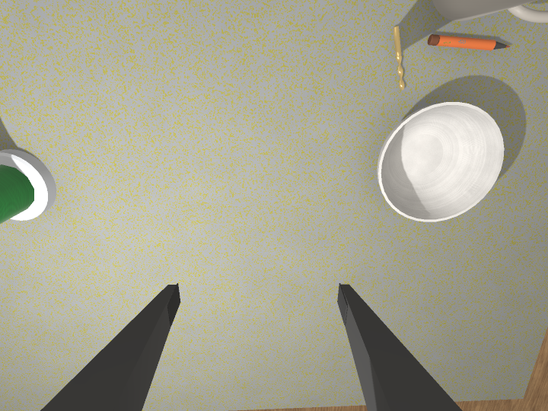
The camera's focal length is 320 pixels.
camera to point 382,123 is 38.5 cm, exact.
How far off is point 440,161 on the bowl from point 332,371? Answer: 38 cm
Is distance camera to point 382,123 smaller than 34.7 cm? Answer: no
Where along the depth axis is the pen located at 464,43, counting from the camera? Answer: 34.3 cm
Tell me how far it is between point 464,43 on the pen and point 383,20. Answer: 9 cm
